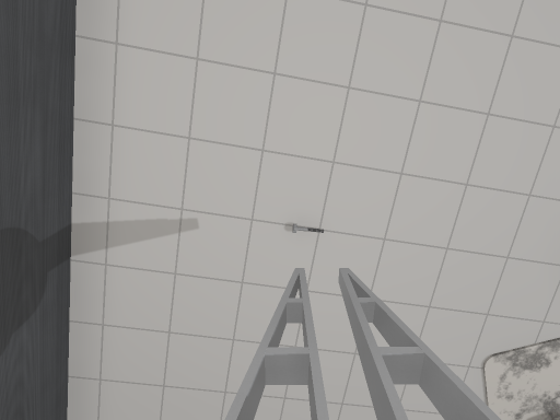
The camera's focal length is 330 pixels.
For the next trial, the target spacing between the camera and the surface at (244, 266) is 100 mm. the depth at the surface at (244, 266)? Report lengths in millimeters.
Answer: ~265 mm
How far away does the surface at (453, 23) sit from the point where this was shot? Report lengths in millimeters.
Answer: ~229 mm
